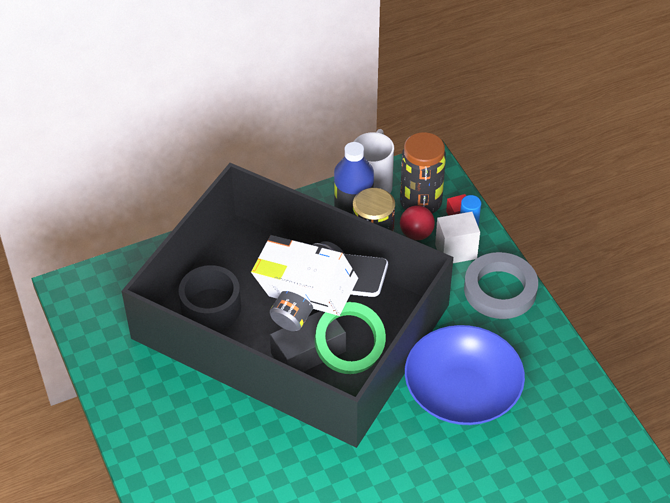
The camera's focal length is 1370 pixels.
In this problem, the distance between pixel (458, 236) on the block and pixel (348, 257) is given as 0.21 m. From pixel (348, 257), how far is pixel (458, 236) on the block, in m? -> 0.21
